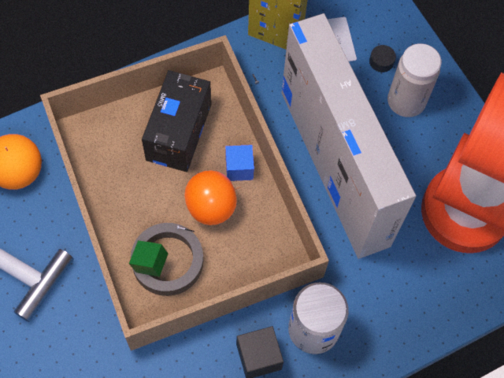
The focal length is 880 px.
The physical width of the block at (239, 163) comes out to 0.04 m.
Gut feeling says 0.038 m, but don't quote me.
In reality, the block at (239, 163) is 0.04 m wide.
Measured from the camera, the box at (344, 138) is 1.181 m away.
